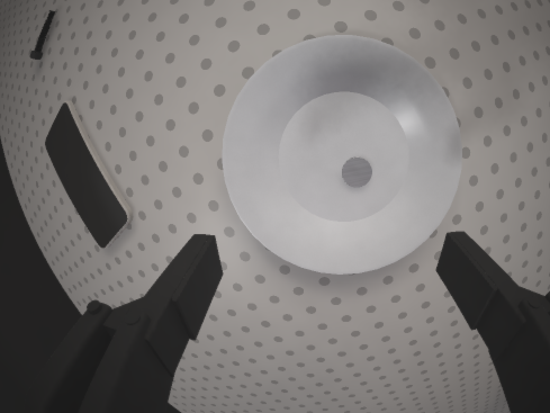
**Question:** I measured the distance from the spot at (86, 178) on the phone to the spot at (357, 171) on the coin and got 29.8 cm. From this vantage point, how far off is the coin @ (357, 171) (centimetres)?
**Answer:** It's 19.5cm away.

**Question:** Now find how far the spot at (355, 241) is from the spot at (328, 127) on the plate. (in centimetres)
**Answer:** Straight line: 9.8cm.

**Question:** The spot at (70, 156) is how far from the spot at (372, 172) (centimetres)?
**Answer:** 34.3cm

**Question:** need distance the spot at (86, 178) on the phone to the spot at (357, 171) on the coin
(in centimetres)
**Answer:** From what you told me, 29.8cm.

